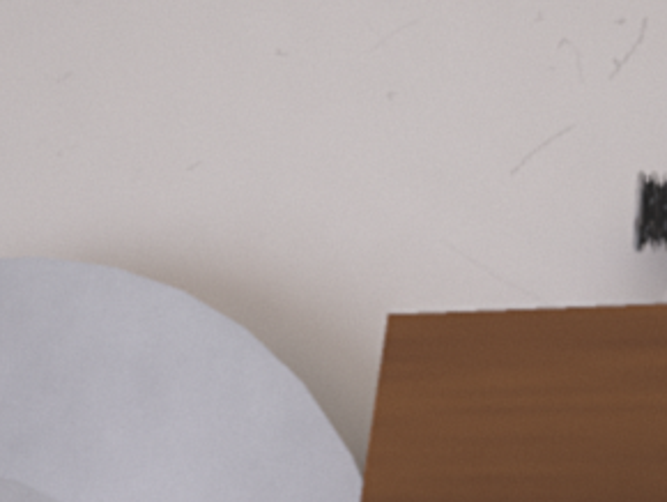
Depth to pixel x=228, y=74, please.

Approx. 30.7 centimeters.

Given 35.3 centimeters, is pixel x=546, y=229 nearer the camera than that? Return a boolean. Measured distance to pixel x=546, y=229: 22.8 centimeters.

True

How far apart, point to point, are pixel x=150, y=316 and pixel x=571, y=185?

Approx. 11.5 centimeters.

